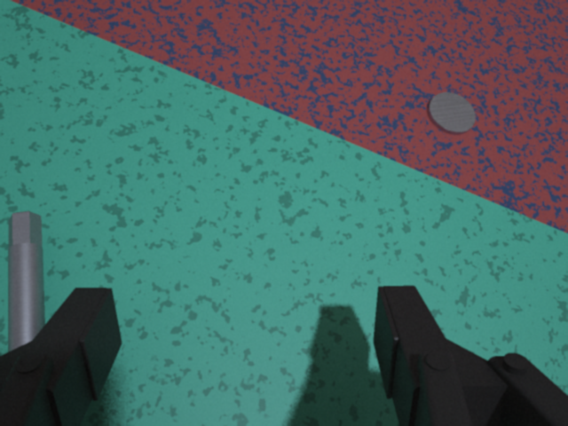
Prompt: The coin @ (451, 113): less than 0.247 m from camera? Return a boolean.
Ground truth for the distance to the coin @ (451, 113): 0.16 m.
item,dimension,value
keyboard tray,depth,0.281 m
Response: true

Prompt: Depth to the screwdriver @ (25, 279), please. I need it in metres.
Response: 0.107 m

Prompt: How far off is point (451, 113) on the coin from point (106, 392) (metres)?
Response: 0.127 m

